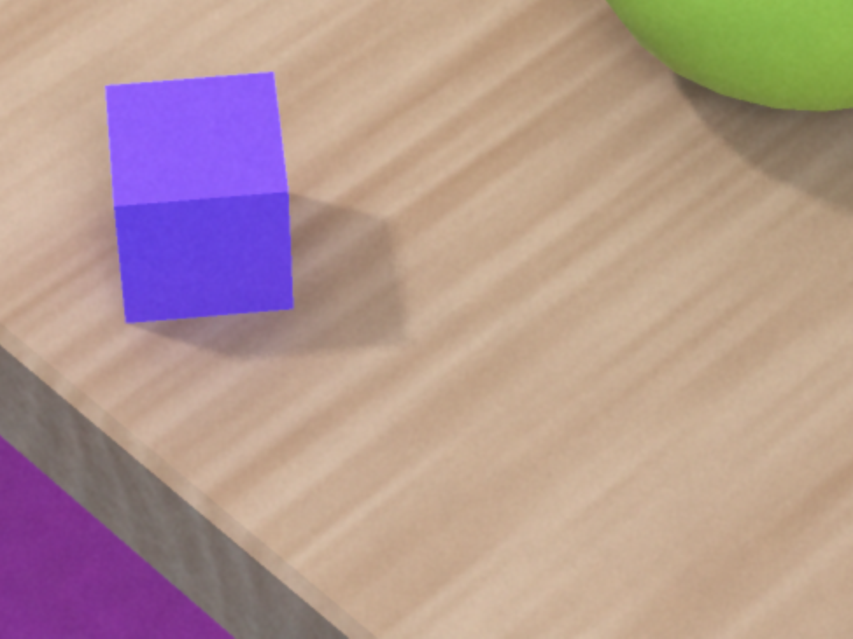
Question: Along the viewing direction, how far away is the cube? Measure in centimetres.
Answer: 49.4

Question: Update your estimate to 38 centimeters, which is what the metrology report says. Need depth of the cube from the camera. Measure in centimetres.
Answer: 38

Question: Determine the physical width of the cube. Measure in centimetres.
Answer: 2.1

